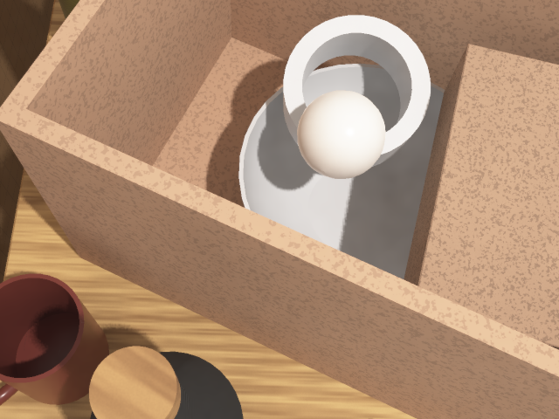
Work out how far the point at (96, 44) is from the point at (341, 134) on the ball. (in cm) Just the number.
15.5

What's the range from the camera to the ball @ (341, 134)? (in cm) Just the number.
43.2

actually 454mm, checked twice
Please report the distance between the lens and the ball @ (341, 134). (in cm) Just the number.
45.4

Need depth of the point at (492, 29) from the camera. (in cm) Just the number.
54

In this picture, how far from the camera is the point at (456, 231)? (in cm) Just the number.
44.4

